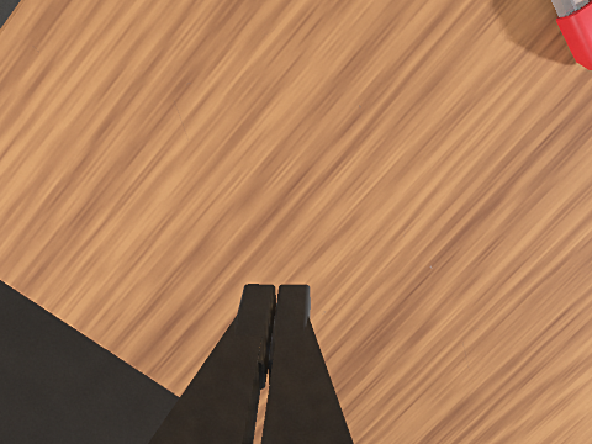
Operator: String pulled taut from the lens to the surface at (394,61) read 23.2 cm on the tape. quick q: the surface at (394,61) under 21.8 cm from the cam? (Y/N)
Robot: N
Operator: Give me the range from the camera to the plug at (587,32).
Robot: Around 21.5 cm
